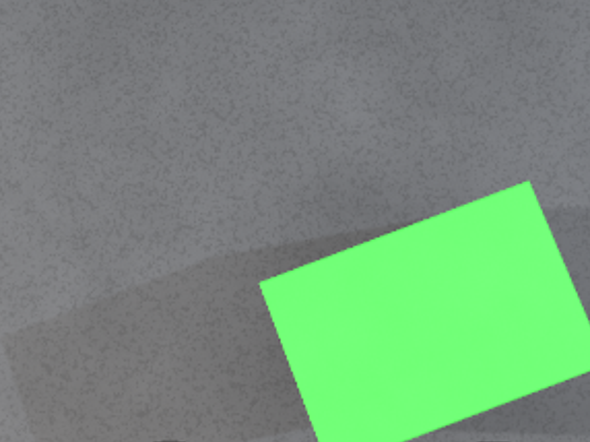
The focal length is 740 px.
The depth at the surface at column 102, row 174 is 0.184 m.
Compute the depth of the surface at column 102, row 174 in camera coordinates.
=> Based on your figure, 0.184 m.
